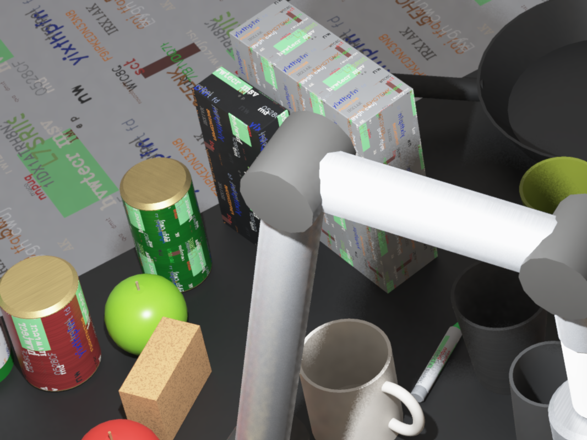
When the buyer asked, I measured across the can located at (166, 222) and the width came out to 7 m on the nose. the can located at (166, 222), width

7 m can't be right. It looks like about 7 cm.

